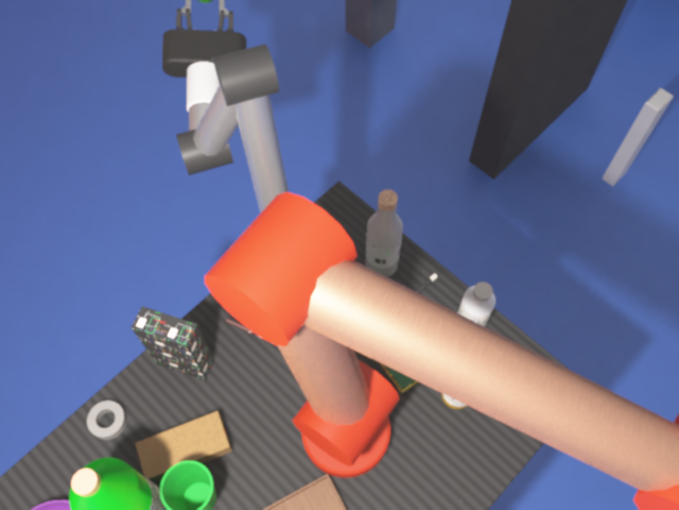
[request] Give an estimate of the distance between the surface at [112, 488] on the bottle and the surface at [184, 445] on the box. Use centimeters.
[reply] 26 centimeters
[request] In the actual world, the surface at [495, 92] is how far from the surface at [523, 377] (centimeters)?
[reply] 154.5 centimeters
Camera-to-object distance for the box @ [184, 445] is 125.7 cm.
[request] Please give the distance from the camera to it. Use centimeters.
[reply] 125.7 centimeters
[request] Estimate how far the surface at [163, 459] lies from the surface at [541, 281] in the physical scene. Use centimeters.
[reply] 160.8 centimeters
